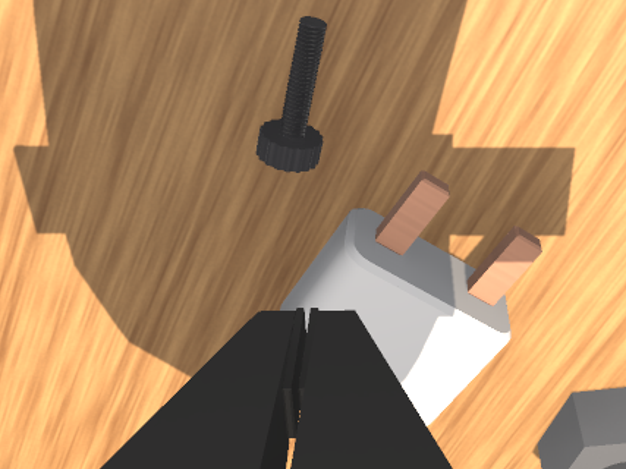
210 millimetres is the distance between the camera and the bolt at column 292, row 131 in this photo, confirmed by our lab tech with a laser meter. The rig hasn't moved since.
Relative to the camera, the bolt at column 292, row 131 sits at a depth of 210 millimetres.
